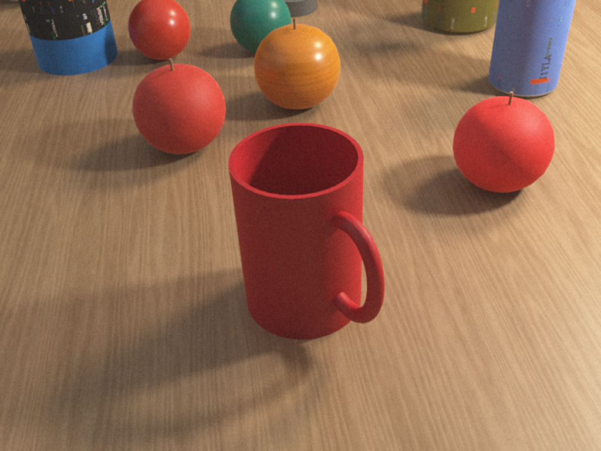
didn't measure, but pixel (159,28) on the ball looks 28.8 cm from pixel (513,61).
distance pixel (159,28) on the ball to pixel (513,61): 35.7 cm.
